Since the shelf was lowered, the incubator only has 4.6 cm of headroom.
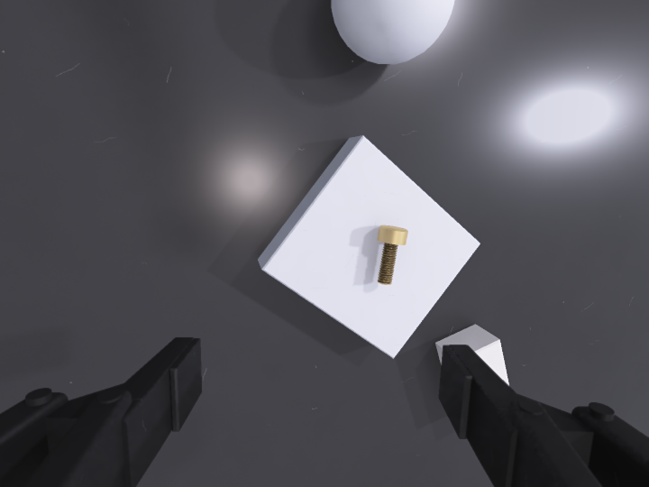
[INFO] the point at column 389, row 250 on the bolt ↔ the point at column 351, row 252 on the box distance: 2.1 cm
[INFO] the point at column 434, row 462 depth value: 28 cm
